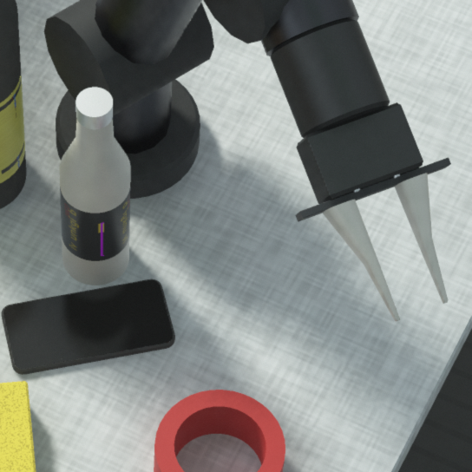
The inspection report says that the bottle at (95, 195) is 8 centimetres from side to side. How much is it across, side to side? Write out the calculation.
Physical size ~ 8.0 cm (as stated)
There's nothing to calculate: the width is 8.0 cm.
